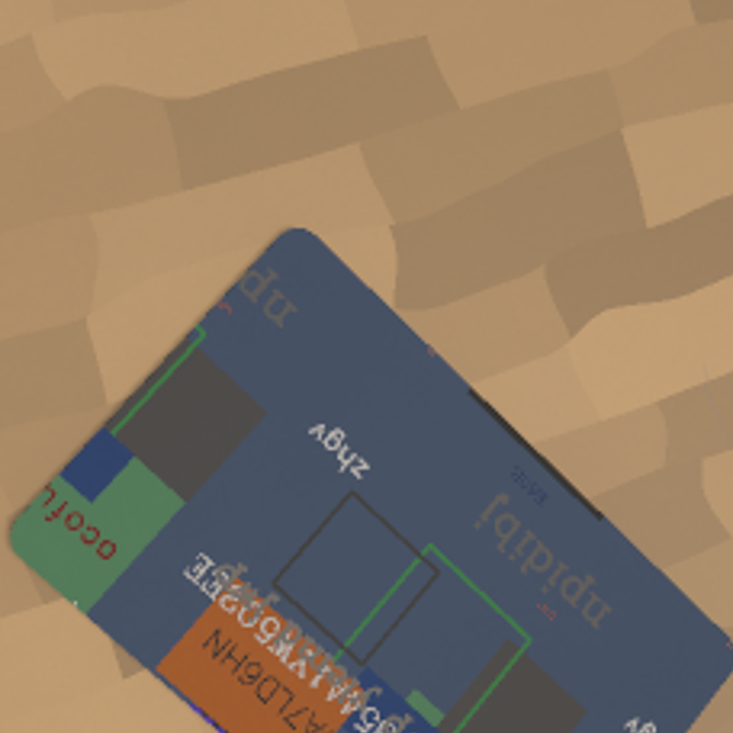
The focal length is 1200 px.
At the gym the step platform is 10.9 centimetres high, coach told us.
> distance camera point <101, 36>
14.7 centimetres
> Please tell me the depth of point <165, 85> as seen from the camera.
14.9 centimetres
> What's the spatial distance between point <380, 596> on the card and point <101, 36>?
7.8 centimetres
